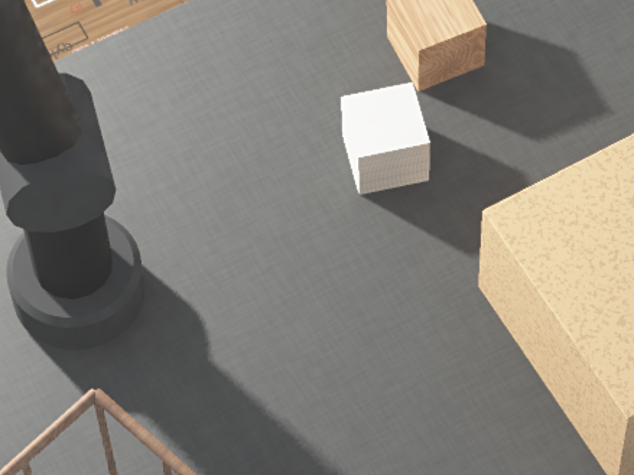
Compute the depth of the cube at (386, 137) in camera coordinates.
Approximately 1.53 meters.
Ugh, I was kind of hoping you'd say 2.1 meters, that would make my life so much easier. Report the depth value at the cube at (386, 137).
Approximately 1.53 meters.
